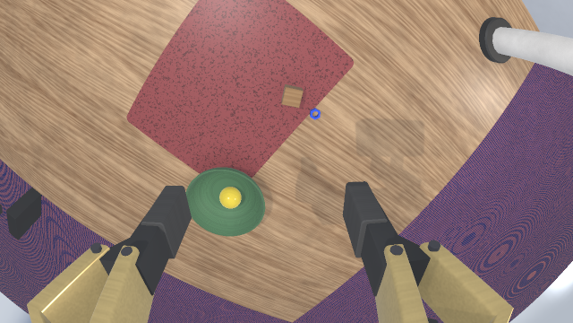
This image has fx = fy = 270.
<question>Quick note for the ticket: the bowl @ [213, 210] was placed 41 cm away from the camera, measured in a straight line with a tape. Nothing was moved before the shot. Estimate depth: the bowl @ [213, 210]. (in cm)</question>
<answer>41 cm</answer>
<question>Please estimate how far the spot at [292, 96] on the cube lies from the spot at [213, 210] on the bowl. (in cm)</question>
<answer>21.5 cm</answer>
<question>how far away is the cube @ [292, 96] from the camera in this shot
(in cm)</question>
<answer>32.4 cm</answer>
